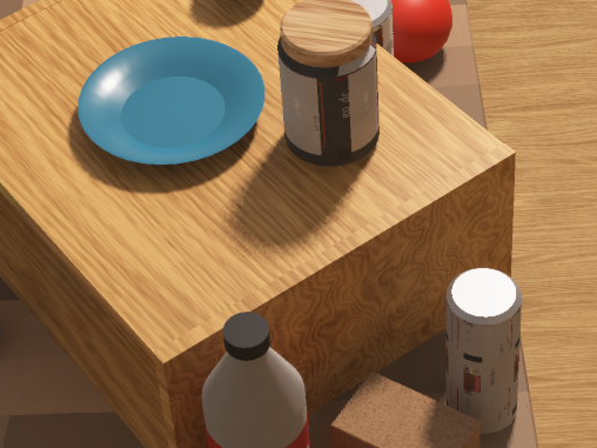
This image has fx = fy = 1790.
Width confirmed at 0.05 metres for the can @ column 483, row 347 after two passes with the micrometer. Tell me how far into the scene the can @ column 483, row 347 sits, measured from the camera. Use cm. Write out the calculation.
Actual size ≈ 5.0 cm (your figure)
Opposite edges: (447, 351), (518, 351)
Apparent size = 518 - 447 = 71 px
Depth = focal length × actual size / apparent size = 1790 × 5.0 / 71 = 126.1 cm
